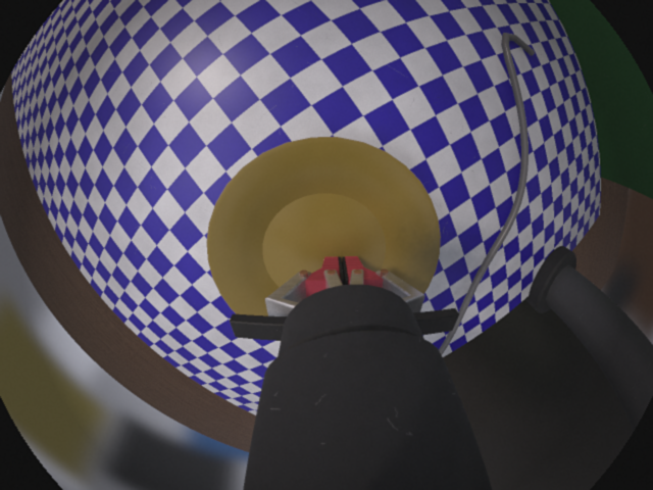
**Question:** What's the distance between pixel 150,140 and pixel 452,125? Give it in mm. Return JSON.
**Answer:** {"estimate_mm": 203}

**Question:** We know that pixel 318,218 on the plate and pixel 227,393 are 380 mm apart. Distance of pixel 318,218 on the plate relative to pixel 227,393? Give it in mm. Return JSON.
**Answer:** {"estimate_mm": 380}

